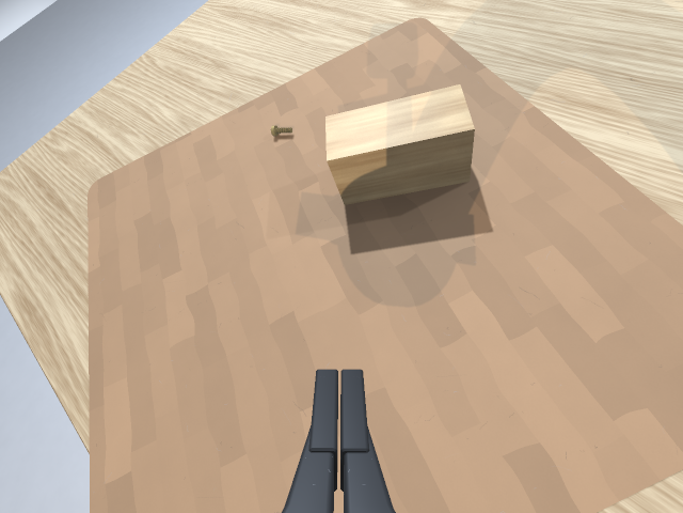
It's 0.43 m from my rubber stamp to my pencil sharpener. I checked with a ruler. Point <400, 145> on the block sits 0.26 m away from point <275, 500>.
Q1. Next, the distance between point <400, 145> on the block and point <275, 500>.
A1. 0.26 m

